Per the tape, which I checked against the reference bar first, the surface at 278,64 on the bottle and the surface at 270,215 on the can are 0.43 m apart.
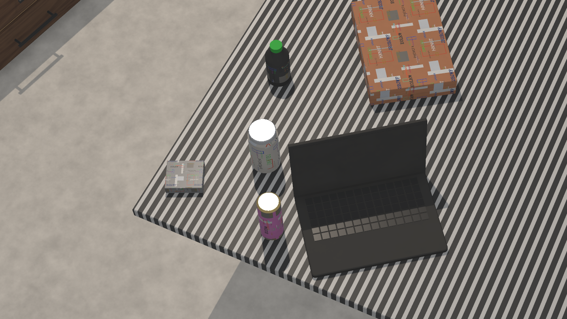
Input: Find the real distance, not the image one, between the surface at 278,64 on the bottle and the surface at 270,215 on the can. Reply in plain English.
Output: The segment joining the surface at 278,64 on the bottle and the surface at 270,215 on the can has a length of 0.43 m.
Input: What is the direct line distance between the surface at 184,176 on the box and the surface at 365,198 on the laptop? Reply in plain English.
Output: In the real scene, the surface at 184,176 on the box and the surface at 365,198 on the laptop are separated by 0.42 m, point to point.
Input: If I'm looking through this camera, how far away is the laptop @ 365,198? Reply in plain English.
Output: Relative to the camera, the laptop @ 365,198 sits at a depth of 2.58 m.
